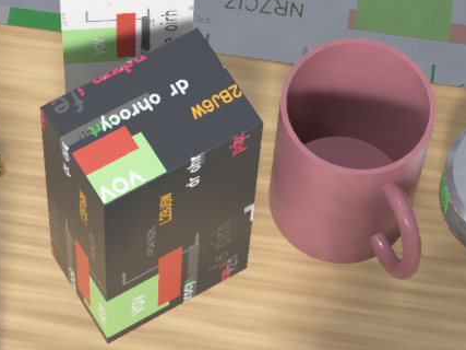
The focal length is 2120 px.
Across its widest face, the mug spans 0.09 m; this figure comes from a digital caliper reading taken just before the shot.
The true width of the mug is 0.09 m.
